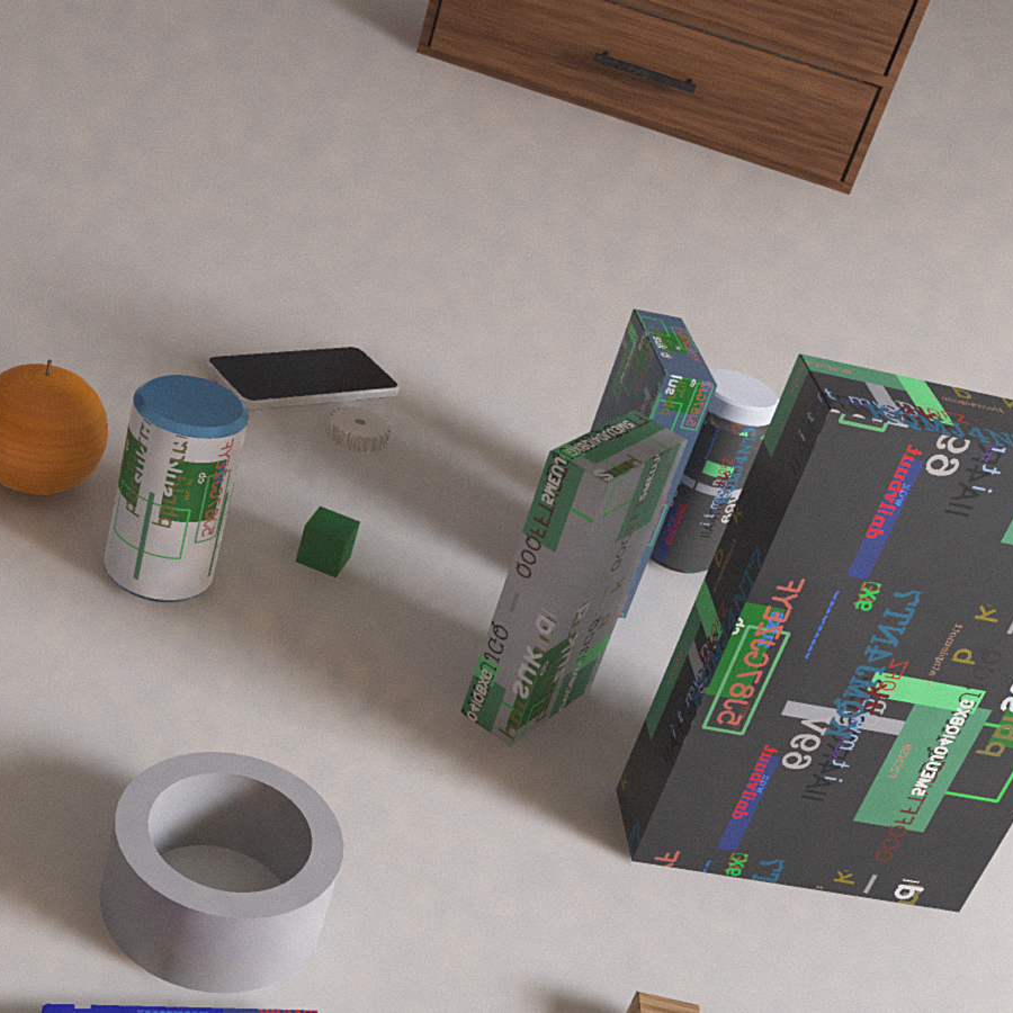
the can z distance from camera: 89 centimetres
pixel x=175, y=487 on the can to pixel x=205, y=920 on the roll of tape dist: 29 centimetres
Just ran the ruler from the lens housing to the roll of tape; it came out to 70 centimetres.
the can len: 14 centimetres
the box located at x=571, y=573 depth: 87 centimetres
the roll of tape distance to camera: 70 centimetres
